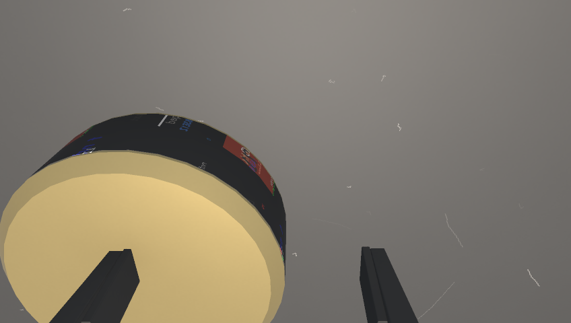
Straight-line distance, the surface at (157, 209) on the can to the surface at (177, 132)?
Approx. 0.023 m
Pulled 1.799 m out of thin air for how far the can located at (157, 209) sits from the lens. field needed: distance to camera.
Approx. 0.105 m
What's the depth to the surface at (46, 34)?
Approx. 0.118 m
